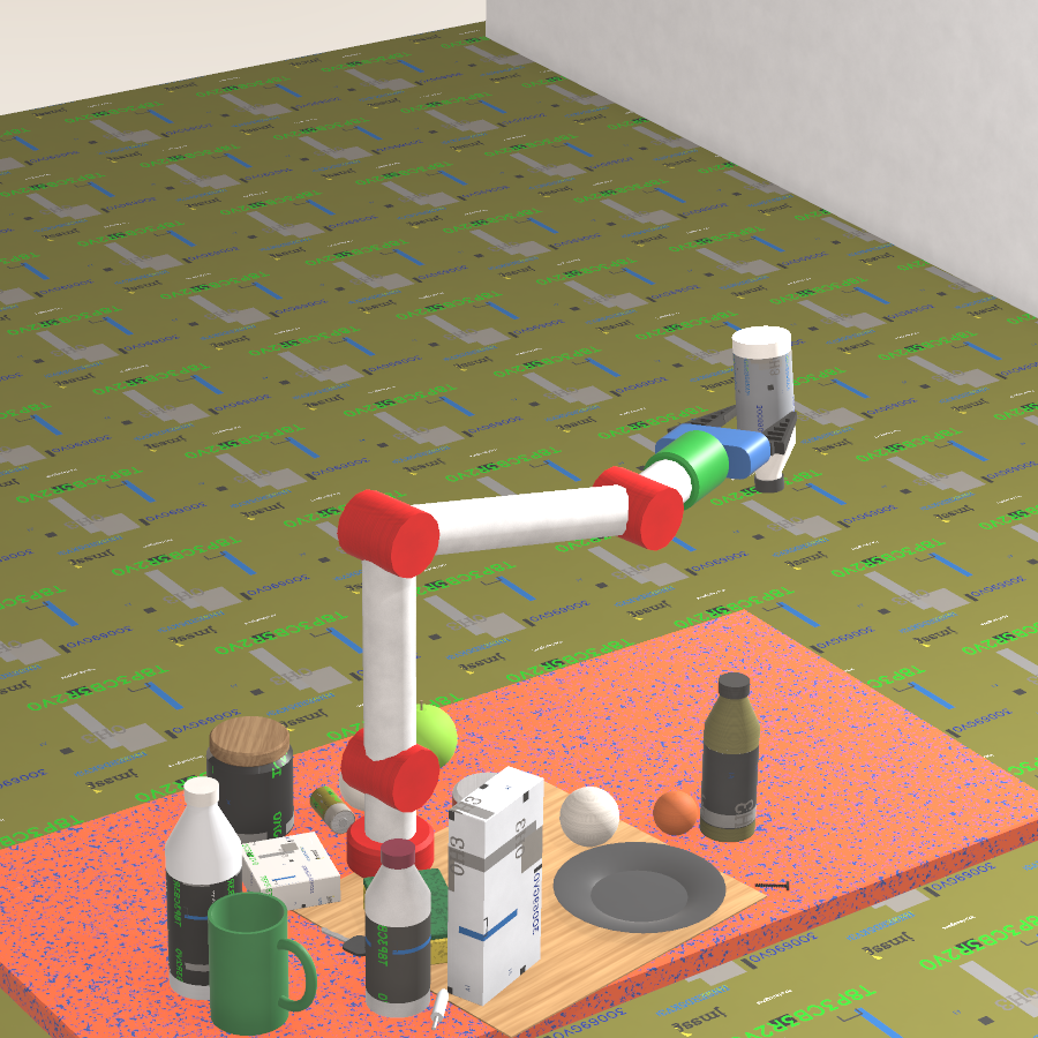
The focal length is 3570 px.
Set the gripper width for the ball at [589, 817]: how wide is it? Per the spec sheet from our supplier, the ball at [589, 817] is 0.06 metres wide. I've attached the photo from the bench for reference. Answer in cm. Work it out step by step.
Real size = 6.0 cm (as stated)
Answer: 6.0 cm
